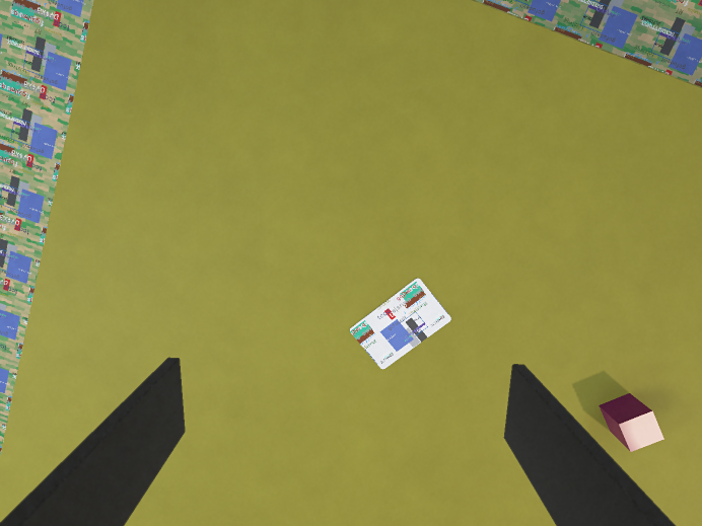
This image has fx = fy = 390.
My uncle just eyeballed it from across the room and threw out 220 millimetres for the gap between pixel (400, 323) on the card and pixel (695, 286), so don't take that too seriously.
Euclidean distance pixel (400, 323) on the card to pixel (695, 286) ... 275 millimetres.
